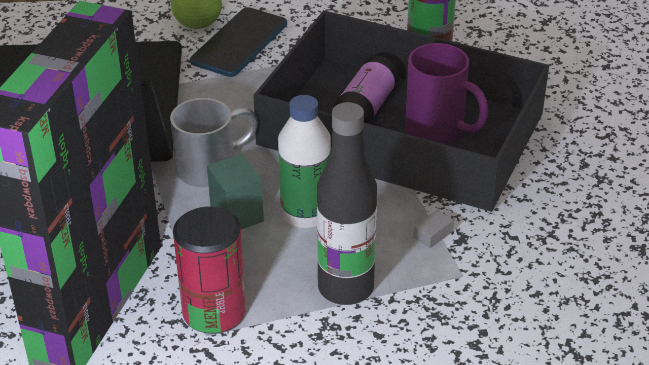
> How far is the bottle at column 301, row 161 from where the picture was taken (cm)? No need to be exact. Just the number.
131
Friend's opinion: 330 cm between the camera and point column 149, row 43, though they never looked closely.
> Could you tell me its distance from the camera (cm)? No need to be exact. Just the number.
163
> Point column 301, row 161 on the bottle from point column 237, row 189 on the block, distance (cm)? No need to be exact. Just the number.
8
